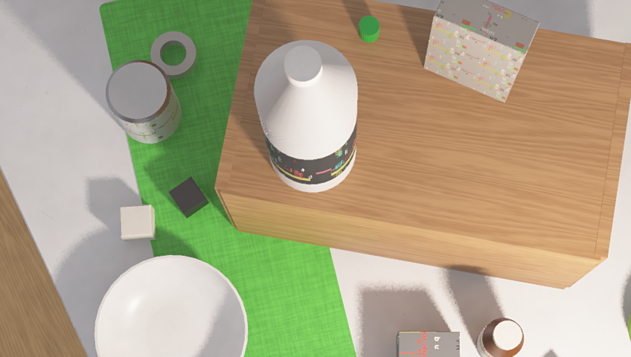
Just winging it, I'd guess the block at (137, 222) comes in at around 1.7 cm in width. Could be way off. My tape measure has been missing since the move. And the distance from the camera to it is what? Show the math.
Real size ~ 3.9 cm
Opposite edges: (120, 223), (154, 222)
Size in the image = sqrt((154 - 120)**2 + (223 - 222)**2) = 34 px
Focal length ~ 1390 px
Depth = focal length * real size / size in the image = 1390 * 3.9 / 34 = 159.4 cm
